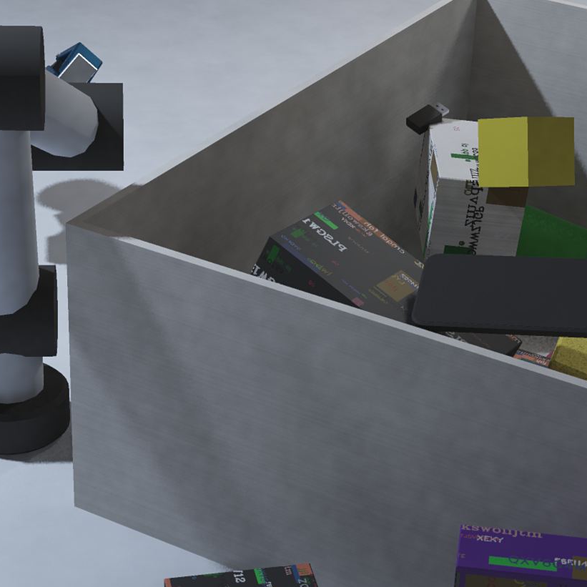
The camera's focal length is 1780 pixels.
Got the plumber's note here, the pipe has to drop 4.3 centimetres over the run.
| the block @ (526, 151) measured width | 5.2 centimetres. |
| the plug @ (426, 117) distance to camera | 146.4 centimetres. |
